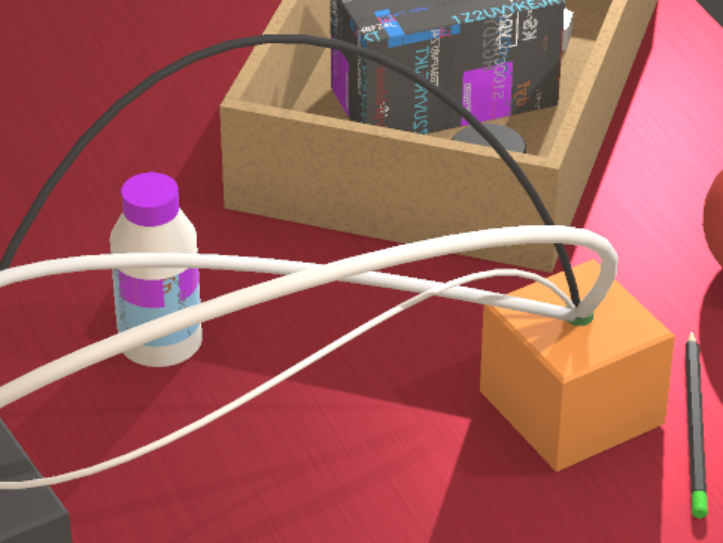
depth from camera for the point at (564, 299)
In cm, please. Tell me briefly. That's 126.3 centimetres.
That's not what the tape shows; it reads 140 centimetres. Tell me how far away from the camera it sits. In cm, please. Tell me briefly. The camera is 140 centimetres from the point at (564, 299).
